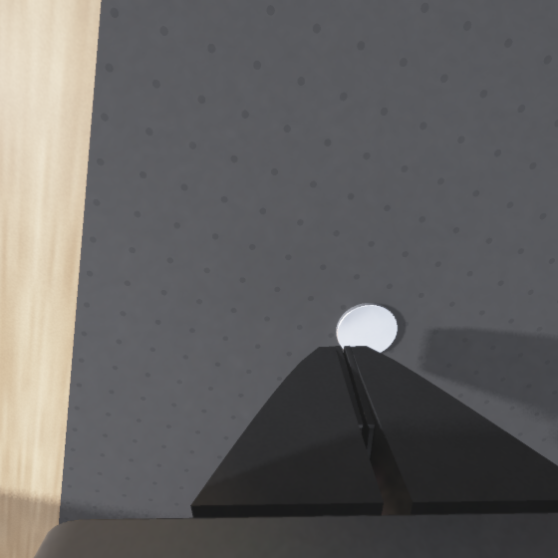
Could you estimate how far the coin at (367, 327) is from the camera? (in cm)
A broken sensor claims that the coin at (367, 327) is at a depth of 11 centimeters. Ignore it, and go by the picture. 12 centimeters.
